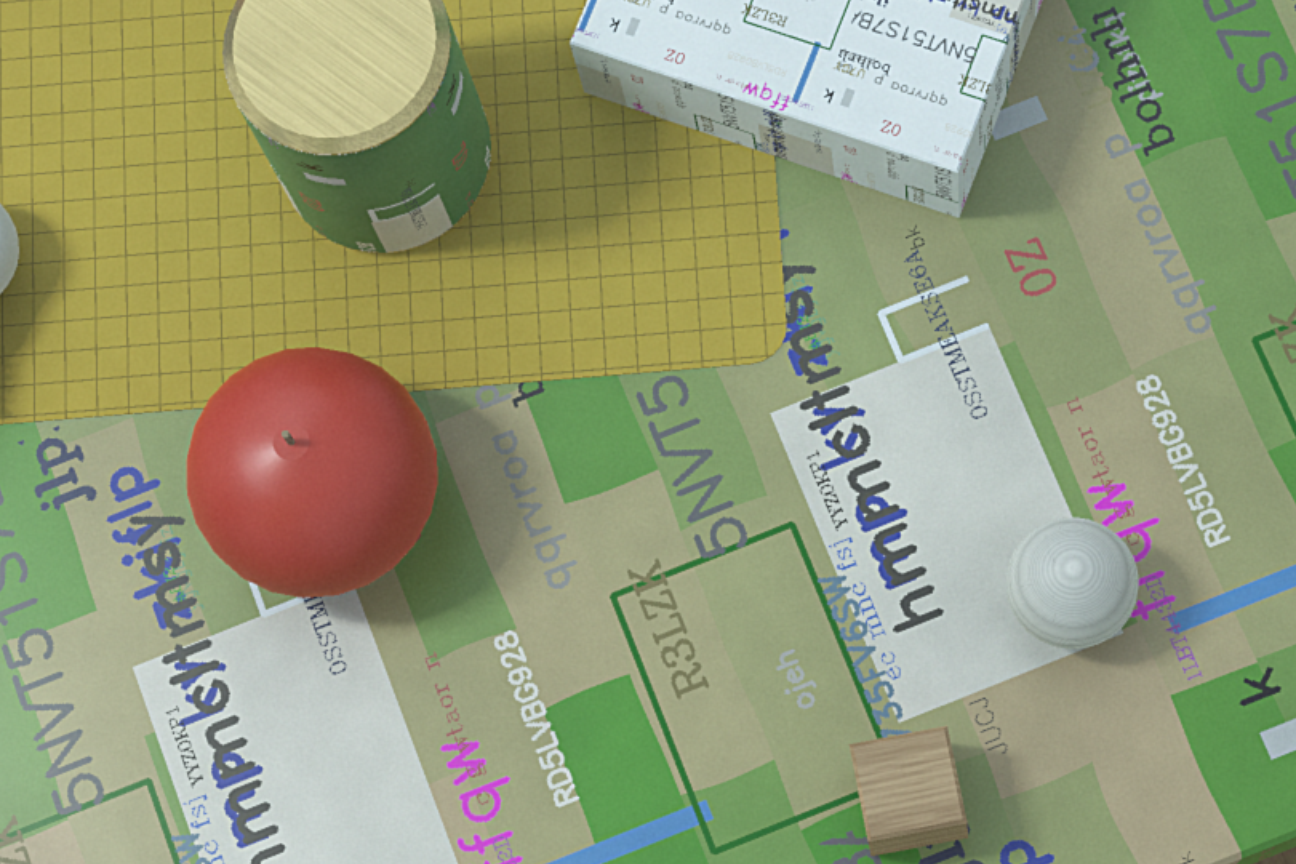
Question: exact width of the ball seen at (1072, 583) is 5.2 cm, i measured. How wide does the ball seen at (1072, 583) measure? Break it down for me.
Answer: Physical size = 5.2 cm (as stated)
So the width is 5.2 cm.
